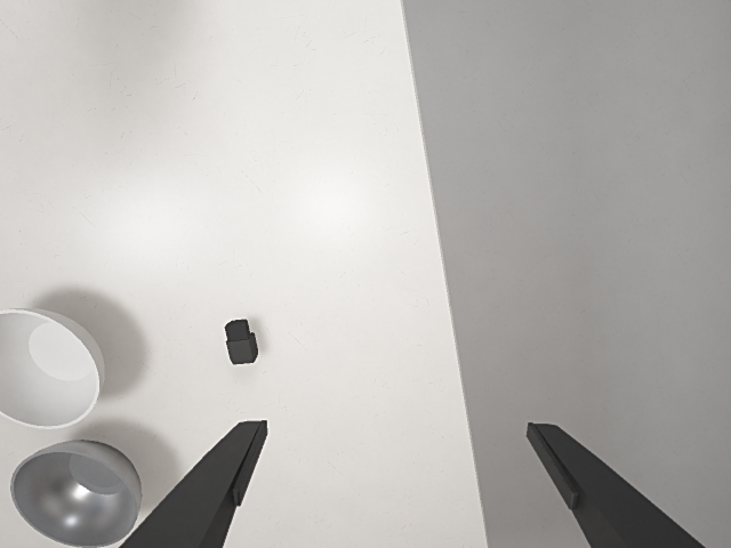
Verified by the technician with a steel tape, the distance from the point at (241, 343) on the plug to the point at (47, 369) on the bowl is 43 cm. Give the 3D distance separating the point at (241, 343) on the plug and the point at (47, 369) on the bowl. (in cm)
It's 43 cm.

